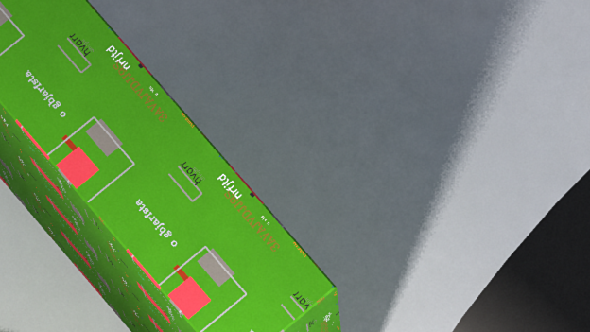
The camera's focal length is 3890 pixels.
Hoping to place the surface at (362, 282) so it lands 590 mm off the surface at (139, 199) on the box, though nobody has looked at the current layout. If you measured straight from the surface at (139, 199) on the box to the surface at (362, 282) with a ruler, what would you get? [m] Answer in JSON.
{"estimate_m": 0.29}

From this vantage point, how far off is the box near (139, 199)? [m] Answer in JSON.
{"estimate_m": 1.53}

